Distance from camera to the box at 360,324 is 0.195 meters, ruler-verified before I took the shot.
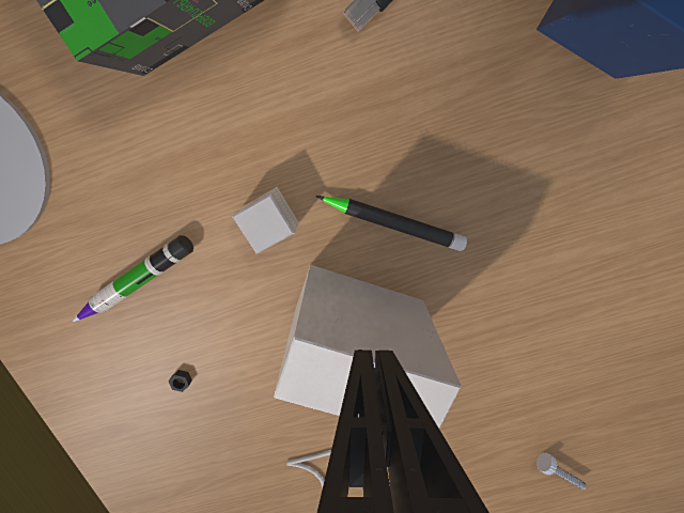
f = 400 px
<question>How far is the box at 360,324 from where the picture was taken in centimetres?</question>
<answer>Depth: 19.5 centimeters.</answer>
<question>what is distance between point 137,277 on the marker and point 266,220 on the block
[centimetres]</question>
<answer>Straight line: 9.1 centimeters.</answer>
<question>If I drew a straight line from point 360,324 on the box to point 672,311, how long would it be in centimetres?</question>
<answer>21.5 centimeters</answer>
